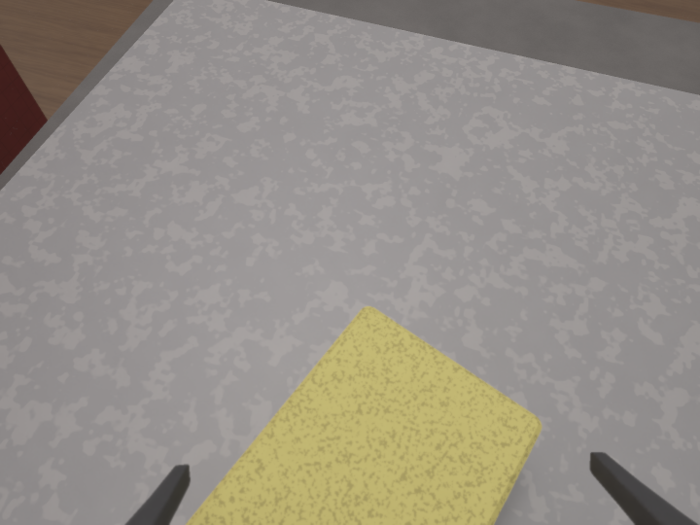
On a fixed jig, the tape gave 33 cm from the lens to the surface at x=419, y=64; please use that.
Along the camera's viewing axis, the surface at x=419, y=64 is 33 cm out.
